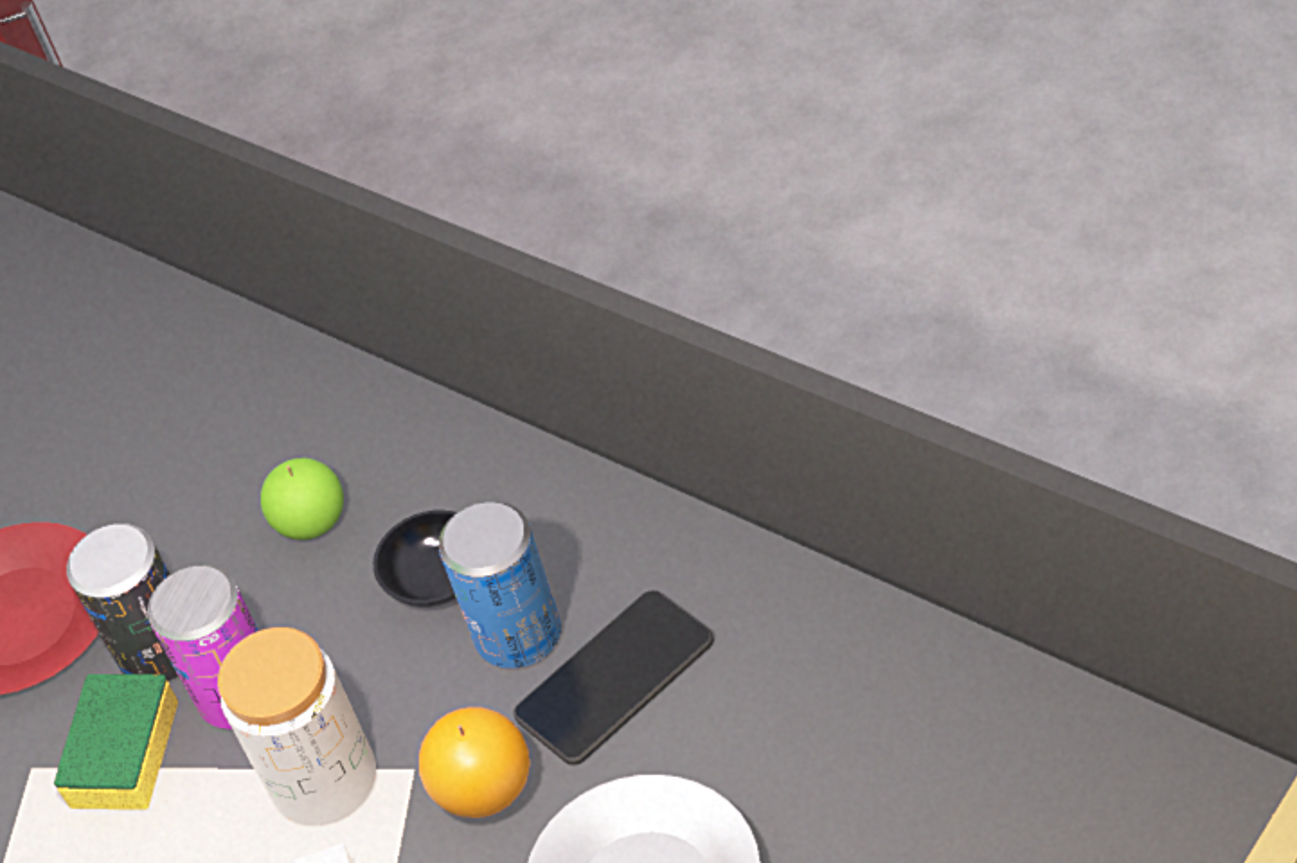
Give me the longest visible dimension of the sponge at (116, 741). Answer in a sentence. It's about 0.1 m long.
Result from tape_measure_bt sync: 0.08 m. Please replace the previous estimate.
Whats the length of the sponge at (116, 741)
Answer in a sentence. The answer is 0.08 m.
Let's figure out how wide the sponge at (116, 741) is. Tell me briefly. 0.05 m wide.
